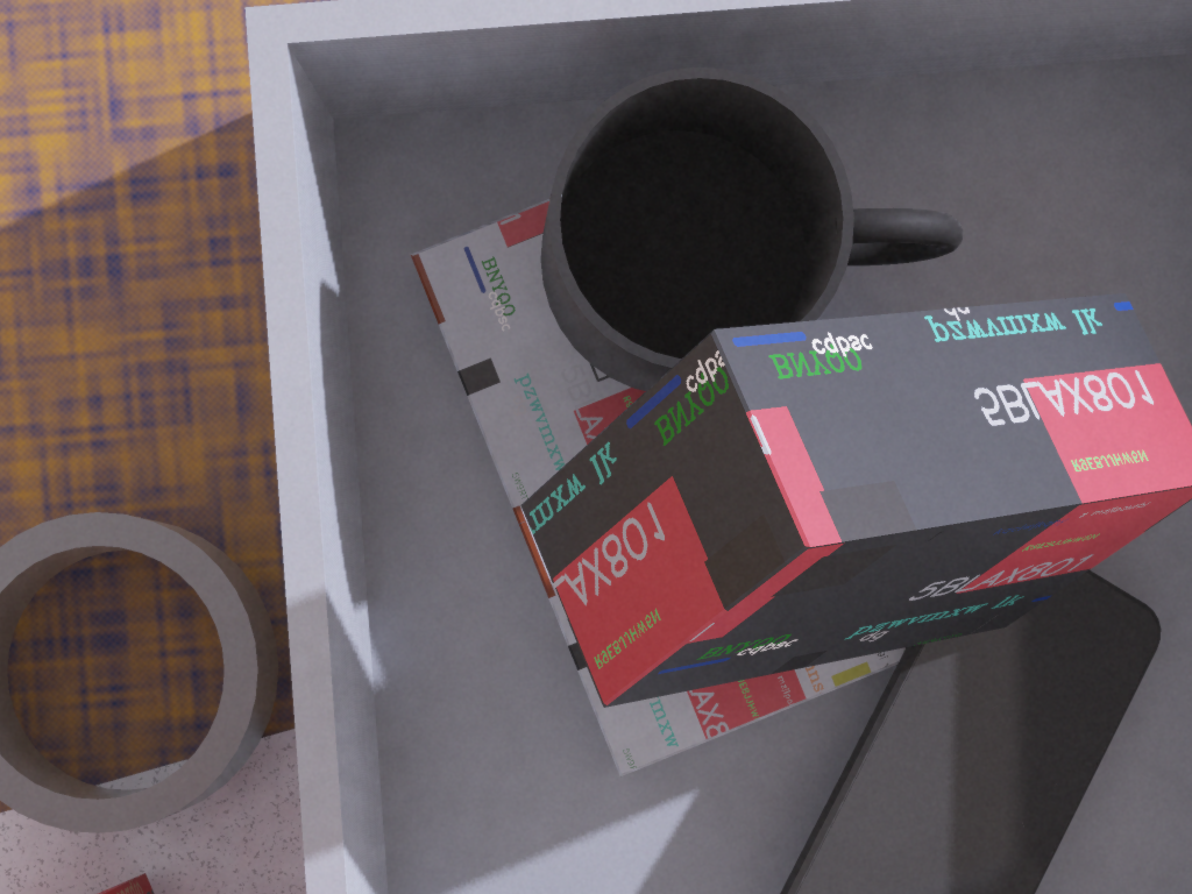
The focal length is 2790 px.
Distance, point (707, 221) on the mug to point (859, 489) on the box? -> roughly 7.2 in
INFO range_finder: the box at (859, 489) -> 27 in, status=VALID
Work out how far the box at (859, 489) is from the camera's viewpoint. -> 27 in
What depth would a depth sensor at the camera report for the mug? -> roughly 33.3 in
